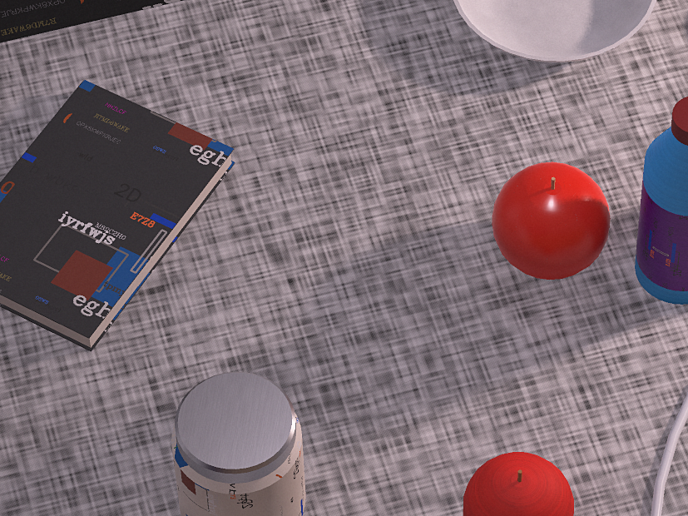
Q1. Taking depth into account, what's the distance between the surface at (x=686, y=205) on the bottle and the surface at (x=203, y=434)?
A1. Close to 34 centimetres.

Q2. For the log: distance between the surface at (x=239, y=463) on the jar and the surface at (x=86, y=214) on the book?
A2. Somewhere around 28 centimetres.

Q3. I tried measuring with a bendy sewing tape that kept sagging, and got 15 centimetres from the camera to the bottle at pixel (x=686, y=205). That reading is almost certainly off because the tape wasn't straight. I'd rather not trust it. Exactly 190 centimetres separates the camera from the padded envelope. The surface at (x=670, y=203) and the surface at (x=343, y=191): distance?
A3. roughly 25 centimetres

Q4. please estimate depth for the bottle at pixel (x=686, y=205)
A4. The bottle at pixel (x=686, y=205) sits about 194 centimetres away.

